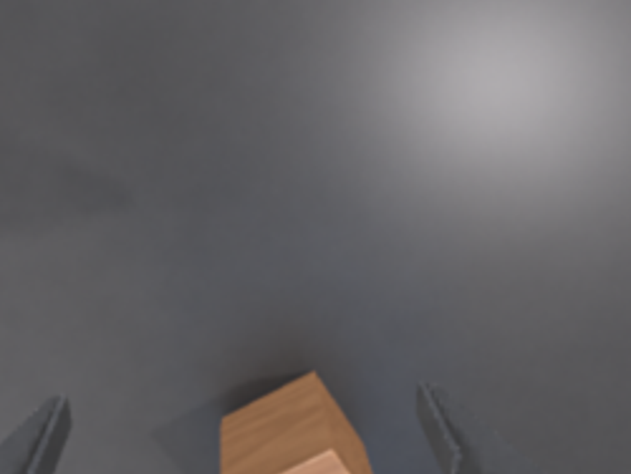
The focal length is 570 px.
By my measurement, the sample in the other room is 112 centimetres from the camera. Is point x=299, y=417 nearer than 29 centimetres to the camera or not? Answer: yep
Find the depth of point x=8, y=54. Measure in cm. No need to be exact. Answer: 19
